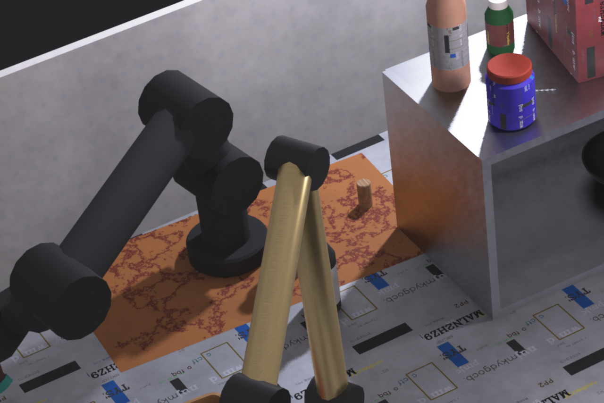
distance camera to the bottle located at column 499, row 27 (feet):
11.4
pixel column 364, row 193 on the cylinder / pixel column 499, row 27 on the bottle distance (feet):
1.3
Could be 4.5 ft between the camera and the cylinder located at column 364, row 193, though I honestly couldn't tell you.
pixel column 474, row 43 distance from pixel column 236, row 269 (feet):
1.7
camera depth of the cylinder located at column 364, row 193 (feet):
12.2
